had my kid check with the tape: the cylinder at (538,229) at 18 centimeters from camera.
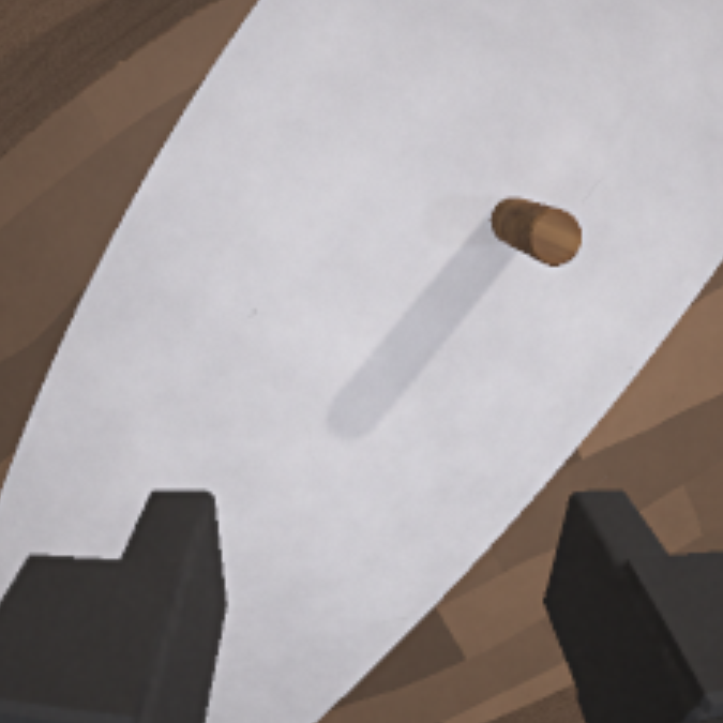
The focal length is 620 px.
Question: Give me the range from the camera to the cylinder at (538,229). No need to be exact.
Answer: 18 centimeters

